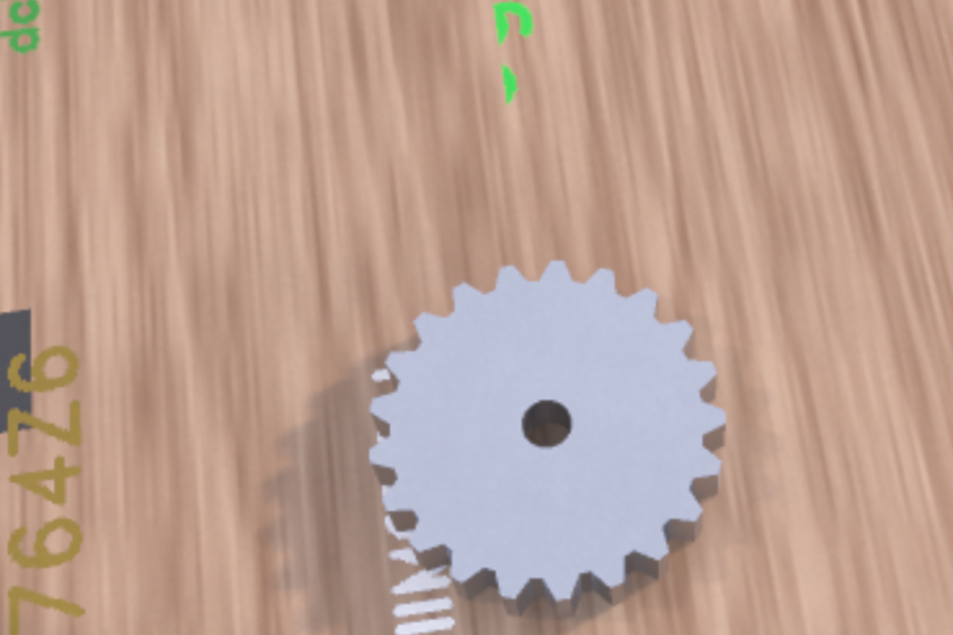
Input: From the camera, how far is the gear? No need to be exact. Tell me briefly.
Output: Approximately 29 cm.
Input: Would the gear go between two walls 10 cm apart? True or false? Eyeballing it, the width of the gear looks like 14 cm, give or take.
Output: true
